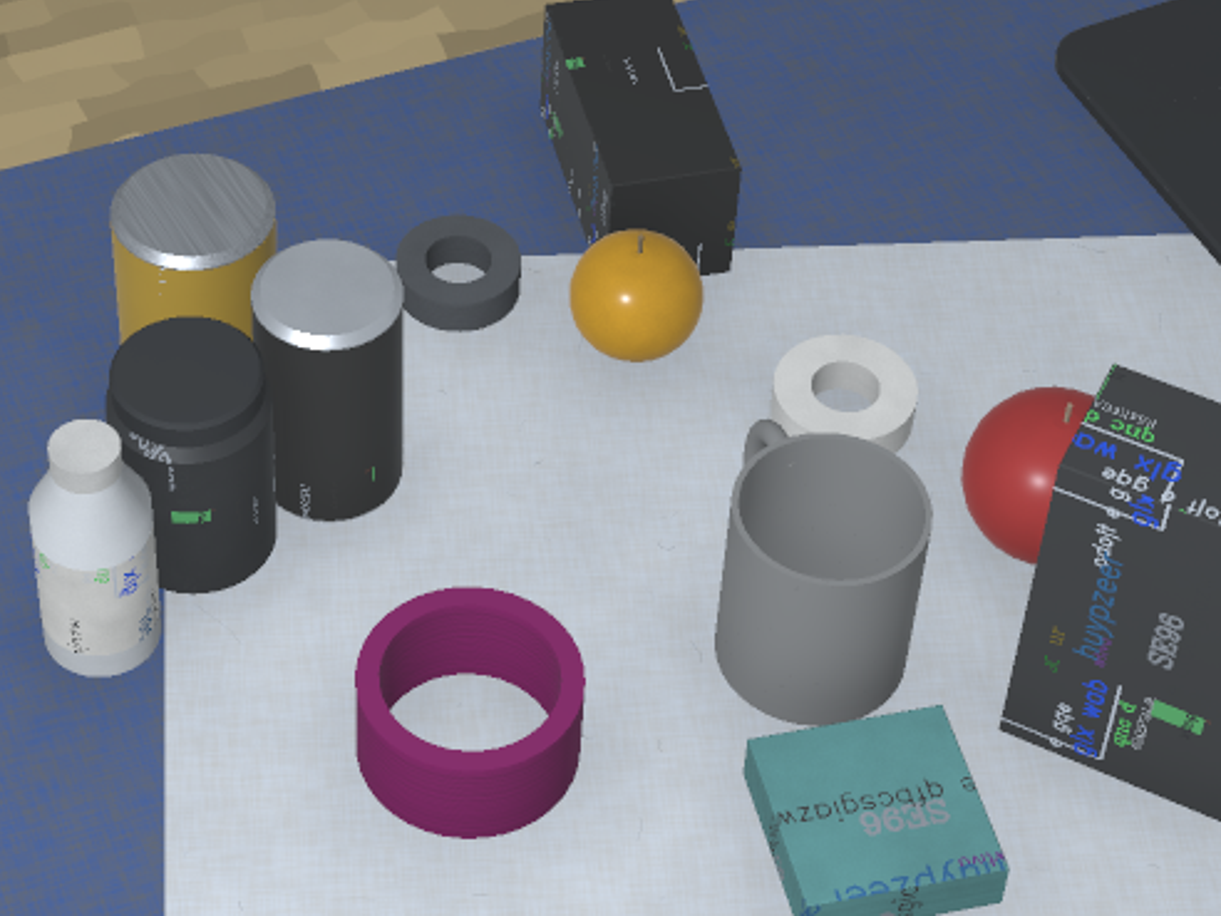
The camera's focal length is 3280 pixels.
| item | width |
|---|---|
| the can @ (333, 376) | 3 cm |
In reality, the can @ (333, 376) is 3 cm wide.
